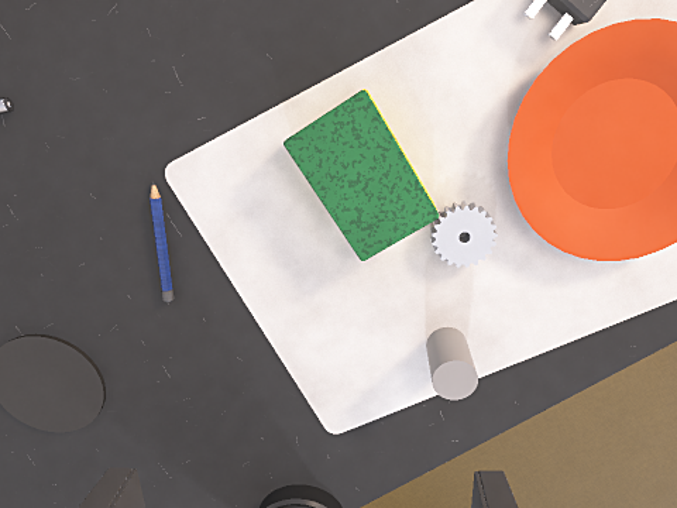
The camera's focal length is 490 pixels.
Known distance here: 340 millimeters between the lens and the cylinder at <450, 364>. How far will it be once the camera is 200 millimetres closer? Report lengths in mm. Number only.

140

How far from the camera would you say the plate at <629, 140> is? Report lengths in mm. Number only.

321

